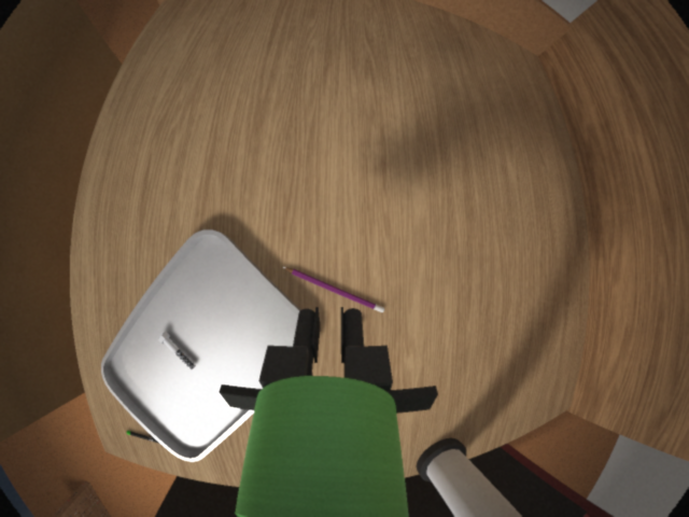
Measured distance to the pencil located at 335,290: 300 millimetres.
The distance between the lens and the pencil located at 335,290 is 300 millimetres.
